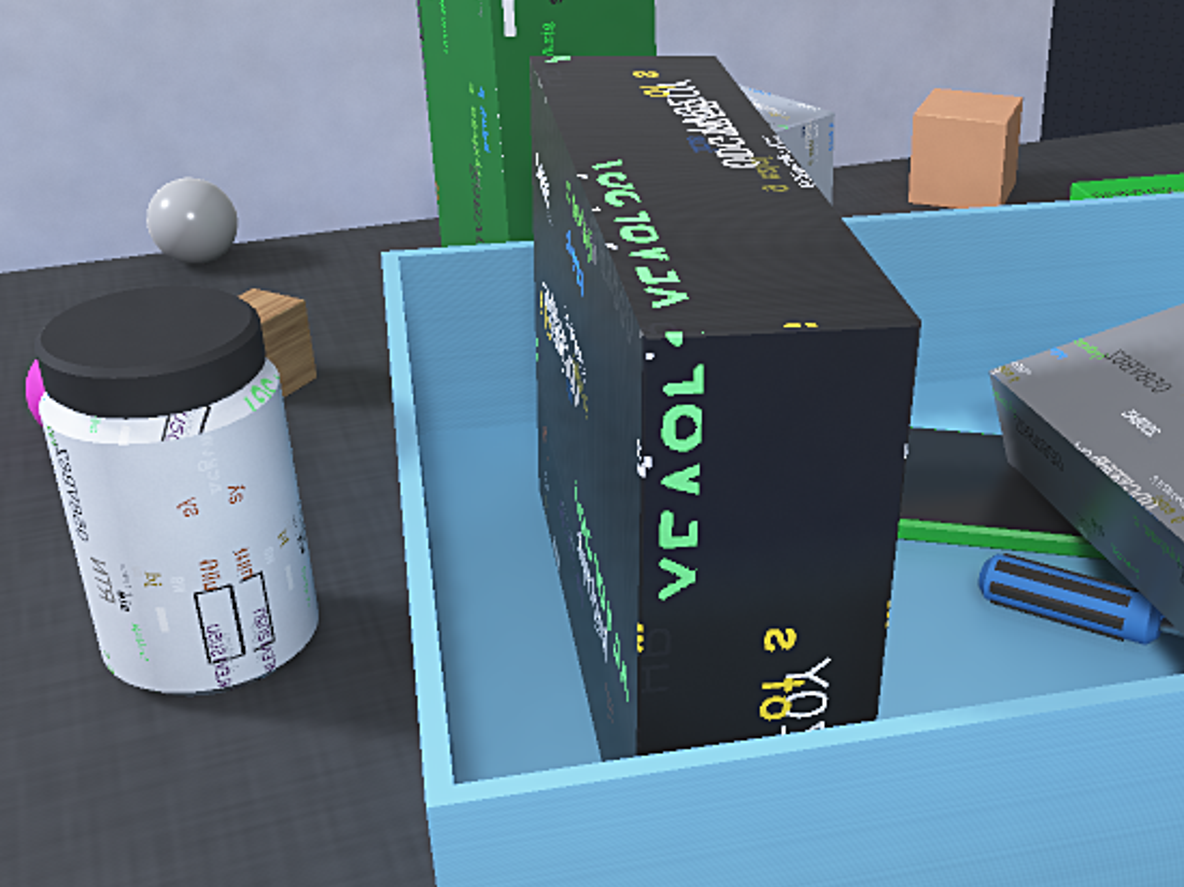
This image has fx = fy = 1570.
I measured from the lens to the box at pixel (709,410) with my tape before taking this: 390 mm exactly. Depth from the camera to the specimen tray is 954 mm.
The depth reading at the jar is 512 mm.
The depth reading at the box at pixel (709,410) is 390 mm.
